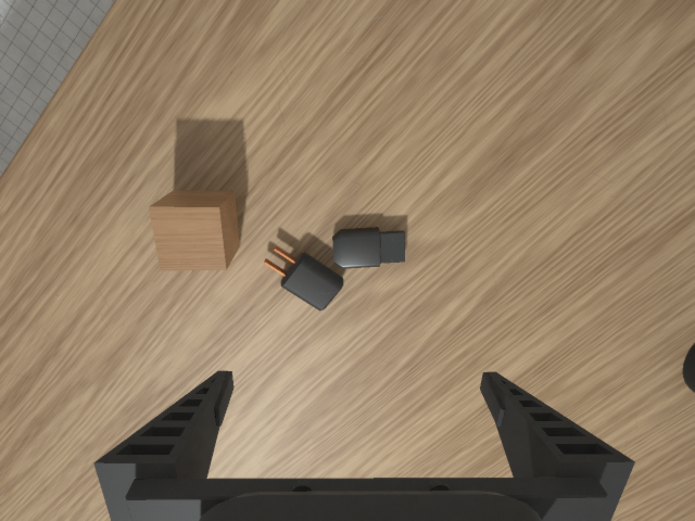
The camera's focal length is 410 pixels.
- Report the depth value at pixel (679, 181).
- 11.6 inches
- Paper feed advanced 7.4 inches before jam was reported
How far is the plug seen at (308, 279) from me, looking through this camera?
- 11.7 inches
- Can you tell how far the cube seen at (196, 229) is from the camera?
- 10 inches
